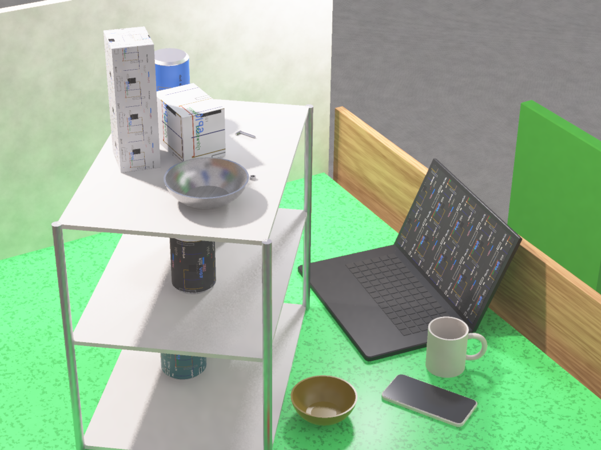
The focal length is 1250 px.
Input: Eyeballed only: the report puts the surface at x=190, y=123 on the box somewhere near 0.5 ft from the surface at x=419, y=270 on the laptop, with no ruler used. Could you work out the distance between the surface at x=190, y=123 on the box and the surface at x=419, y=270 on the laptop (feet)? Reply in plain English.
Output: approx 2.4 ft
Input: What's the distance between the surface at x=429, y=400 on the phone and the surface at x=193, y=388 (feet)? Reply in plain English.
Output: Around 1.4 ft.
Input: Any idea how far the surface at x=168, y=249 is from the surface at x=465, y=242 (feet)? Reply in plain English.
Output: Close to 1.9 ft.
